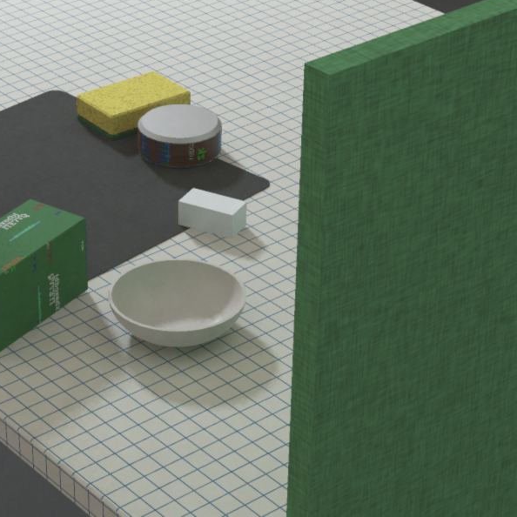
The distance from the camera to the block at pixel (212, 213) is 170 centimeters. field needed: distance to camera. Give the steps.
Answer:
Depth = 170.0 cm (your figure)
No estimate is needed, so the answer is 170.0 cm.
